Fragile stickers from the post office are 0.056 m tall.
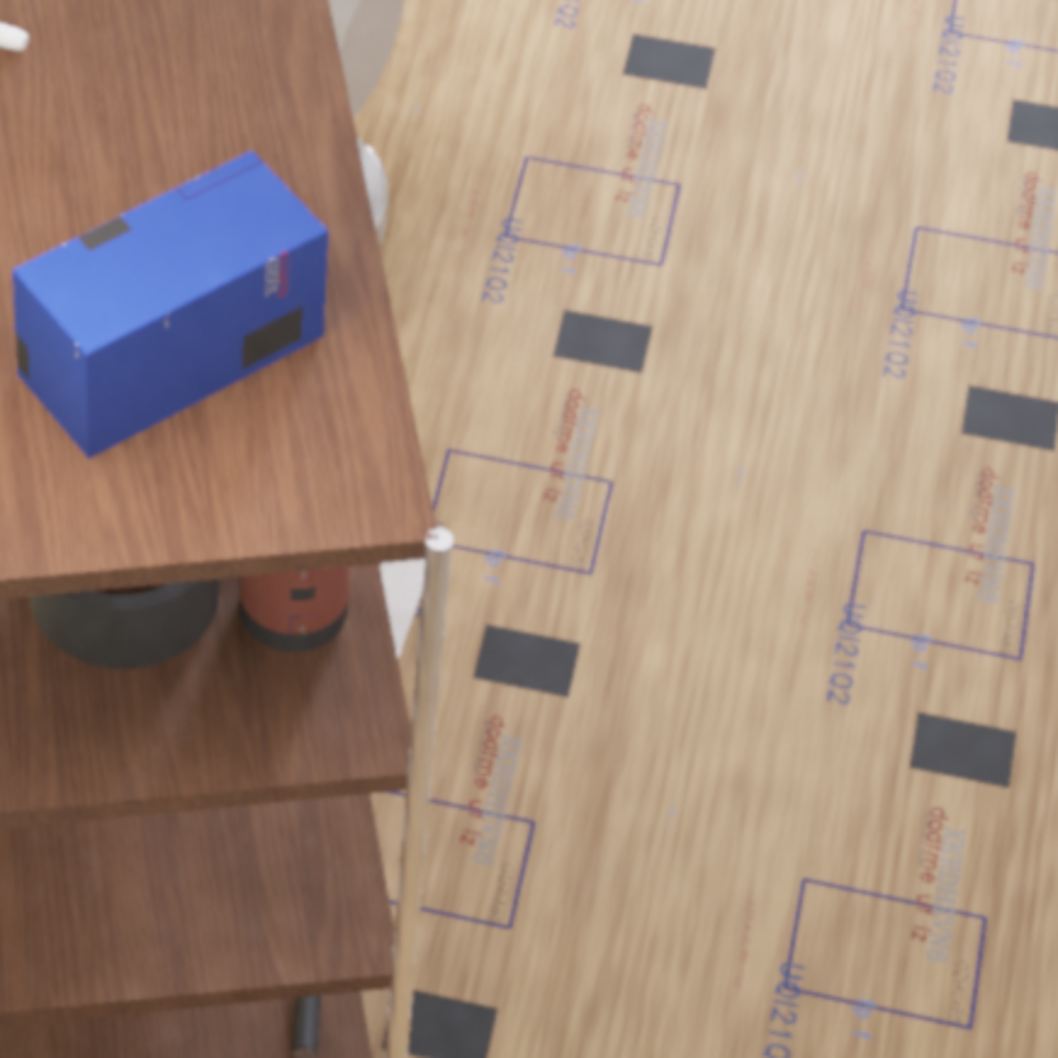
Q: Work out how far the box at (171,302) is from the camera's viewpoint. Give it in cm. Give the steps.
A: Physical size ≈ 9.1 cm
Edges: (127, 212), (216, 391)
Size in pixels = √((216 − 127)² + (391 − 212)²) = 200 px
Focal length ≈ 3850 px
Distance = focal length × physical size ÷ size in pixels = 3850 × 9.1 ÷ 200 = 175.2 cm
